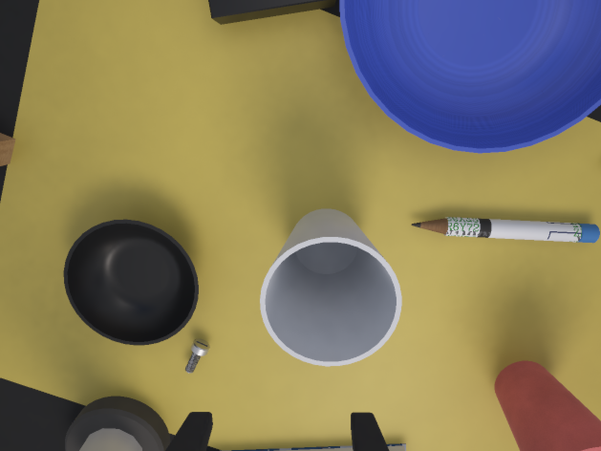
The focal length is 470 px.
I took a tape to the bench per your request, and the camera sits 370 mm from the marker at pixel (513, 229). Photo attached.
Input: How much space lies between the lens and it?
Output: 370 mm
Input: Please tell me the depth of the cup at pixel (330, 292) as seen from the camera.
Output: 368 mm
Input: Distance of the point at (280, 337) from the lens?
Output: 291 mm
